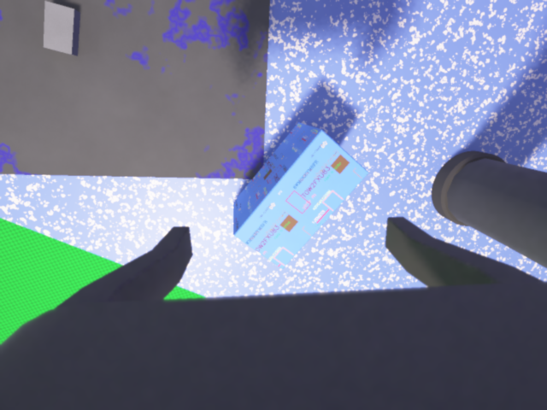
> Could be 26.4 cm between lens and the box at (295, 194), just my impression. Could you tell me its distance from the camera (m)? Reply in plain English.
Around 0.265 m.
